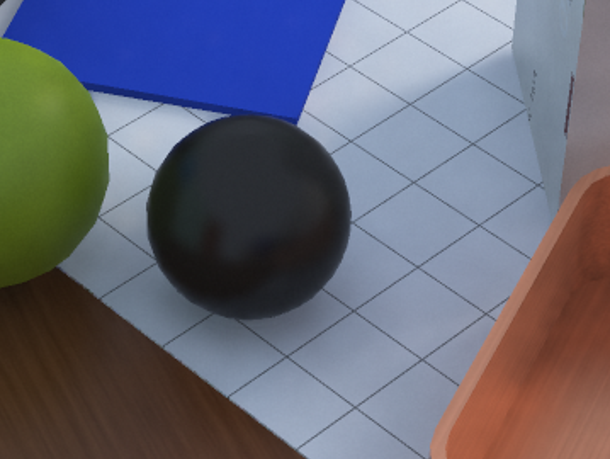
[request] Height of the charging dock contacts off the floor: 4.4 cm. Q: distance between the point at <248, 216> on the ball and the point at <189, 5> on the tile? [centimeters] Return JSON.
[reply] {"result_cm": 16}
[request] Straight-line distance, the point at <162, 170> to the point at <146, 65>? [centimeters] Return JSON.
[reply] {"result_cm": 10.8}
